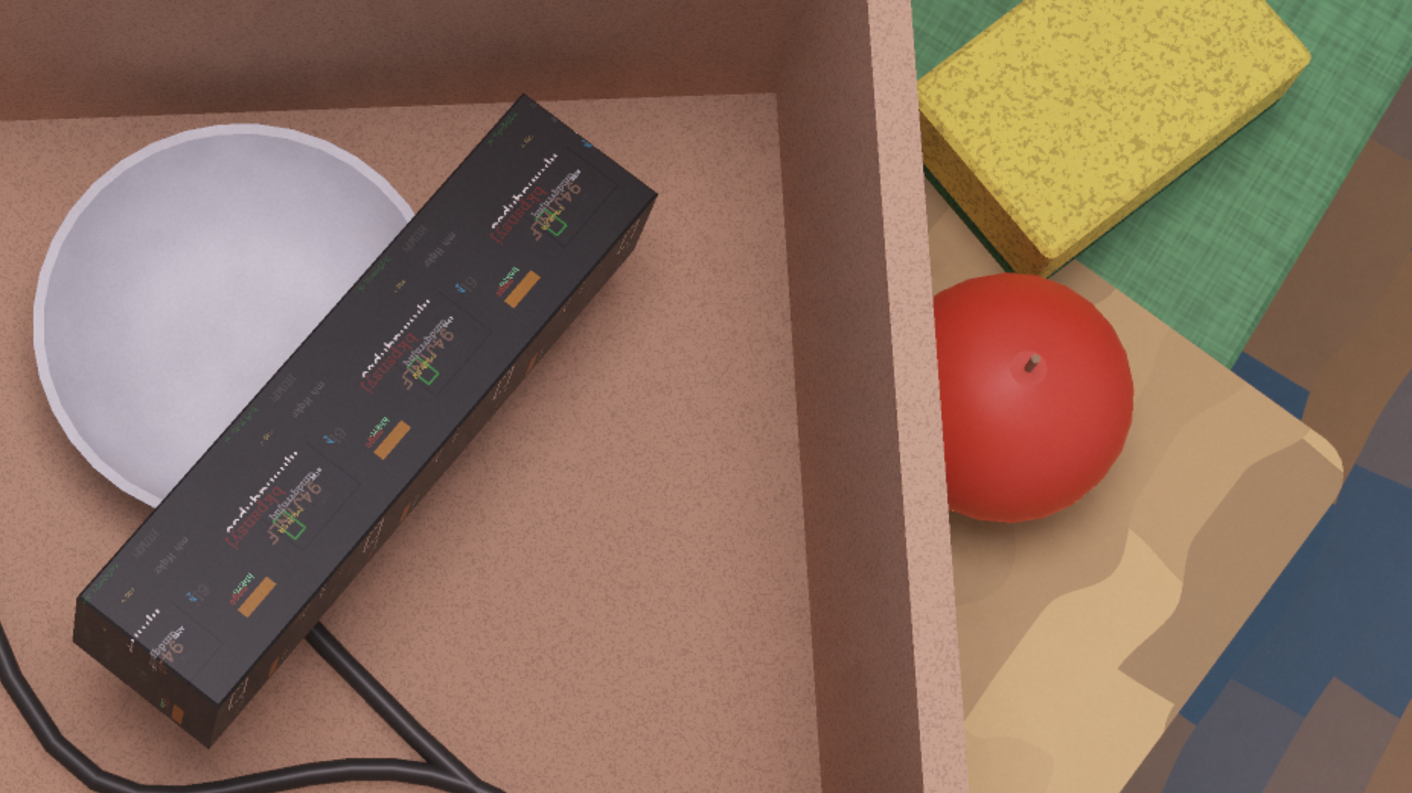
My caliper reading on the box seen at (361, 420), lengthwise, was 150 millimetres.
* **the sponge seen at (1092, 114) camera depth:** 741 millimetres
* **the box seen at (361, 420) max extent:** 150 millimetres
